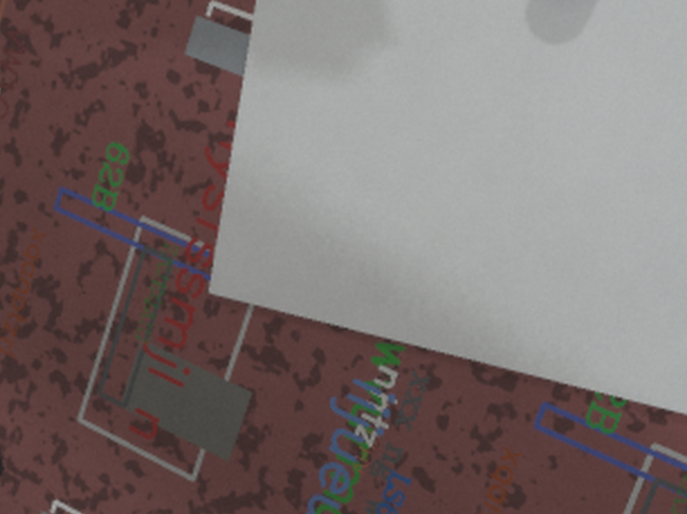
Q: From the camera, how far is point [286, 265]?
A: approximately 0.28 meters
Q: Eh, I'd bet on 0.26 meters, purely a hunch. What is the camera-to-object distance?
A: approximately 0.28 meters
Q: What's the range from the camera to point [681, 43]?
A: approximately 0.232 meters
